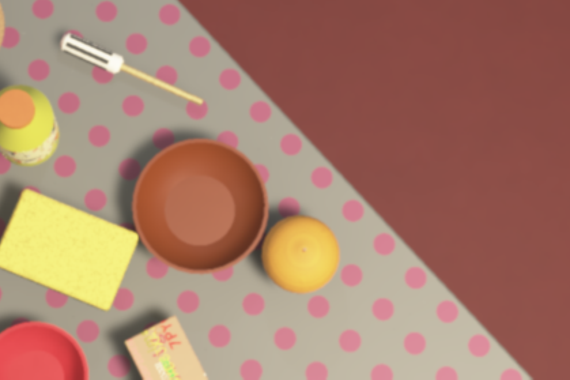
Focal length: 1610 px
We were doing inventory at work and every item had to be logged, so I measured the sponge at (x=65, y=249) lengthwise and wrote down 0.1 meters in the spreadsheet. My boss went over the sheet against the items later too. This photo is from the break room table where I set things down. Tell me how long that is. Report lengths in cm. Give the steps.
Real size ≈ 10.0 cm (as stated)
No estimate is needed, so the answer is 10.0 cm.
